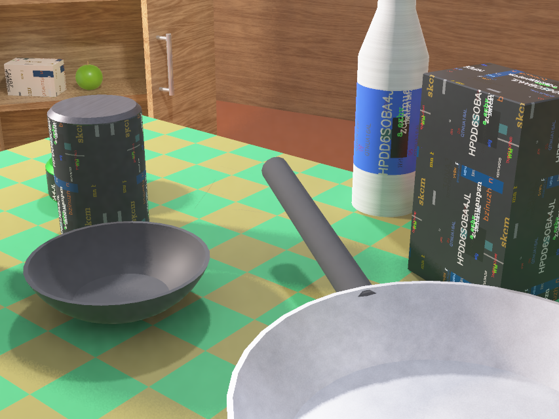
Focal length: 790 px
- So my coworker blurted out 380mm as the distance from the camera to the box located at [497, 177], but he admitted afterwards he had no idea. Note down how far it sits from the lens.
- roughly 508mm
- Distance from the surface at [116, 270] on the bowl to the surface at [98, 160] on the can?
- roughly 87mm
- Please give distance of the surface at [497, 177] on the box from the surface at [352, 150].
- roughly 2493mm
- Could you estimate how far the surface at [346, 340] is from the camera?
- roughly 480mm
